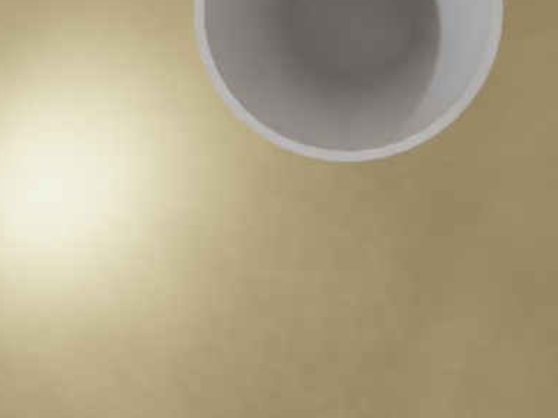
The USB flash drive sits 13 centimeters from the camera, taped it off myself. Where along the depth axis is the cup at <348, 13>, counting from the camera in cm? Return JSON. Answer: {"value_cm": 25.2}
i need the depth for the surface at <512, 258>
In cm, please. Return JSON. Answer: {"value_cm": 28.2}
